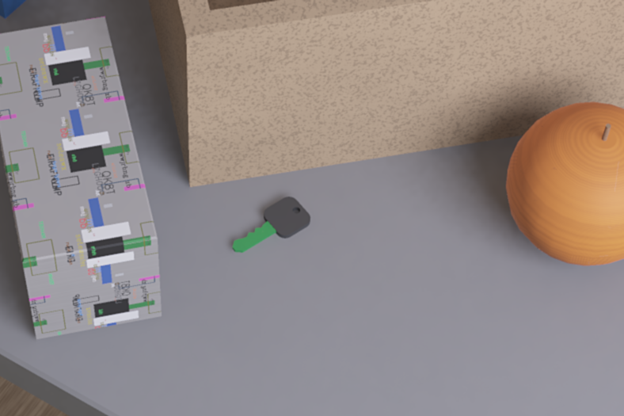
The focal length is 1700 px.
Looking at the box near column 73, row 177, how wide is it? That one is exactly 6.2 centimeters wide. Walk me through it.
True size: about 6.2 cm (your figure)
Answer: 6.2 cm
